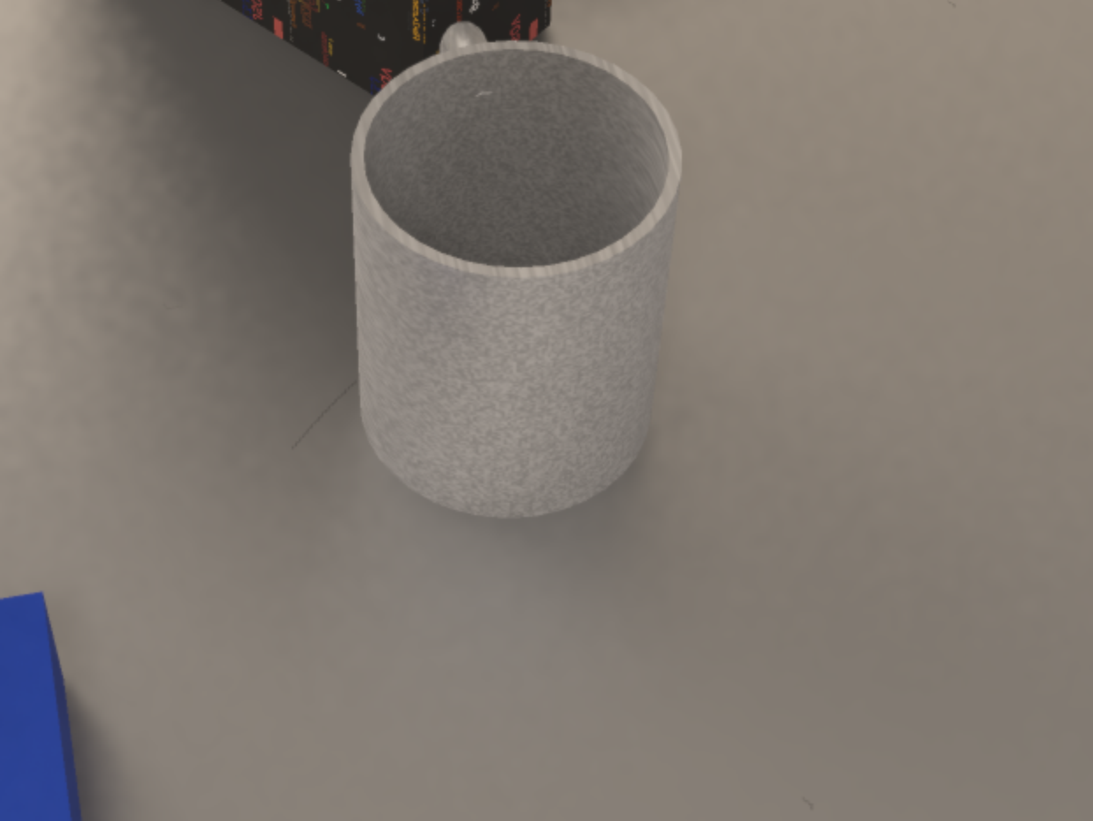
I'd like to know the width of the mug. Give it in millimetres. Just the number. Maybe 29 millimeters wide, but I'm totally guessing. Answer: 73
